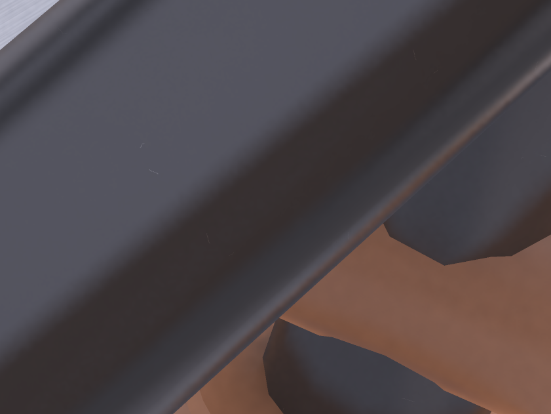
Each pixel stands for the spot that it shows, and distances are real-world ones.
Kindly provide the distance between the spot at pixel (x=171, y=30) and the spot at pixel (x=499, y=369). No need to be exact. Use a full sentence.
Going straight from the spot at pixel (x=171, y=30) to the spot at pixel (x=499, y=369) covers 21 cm.
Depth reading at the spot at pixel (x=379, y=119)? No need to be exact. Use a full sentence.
The spot at pixel (x=379, y=119) is at a depth of 32 cm.
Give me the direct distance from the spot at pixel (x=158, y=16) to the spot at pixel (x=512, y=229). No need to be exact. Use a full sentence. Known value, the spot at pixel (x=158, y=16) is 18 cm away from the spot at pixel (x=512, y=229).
The straight-line distance between the spot at pixel (x=158, y=16) and the spot at pixel (x=512, y=229) is 18 cm.
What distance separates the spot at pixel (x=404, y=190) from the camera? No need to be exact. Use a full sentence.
The camera depth at the spot at pixel (x=404, y=190) is 35 cm.
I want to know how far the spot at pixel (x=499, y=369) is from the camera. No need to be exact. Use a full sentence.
The distance from the camera to the spot at pixel (x=499, y=369) is 50 cm.
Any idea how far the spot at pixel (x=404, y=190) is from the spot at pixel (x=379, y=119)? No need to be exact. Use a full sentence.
The vector from the spot at pixel (x=404, y=190) to the spot at pixel (x=379, y=119) has a length of 3 cm.
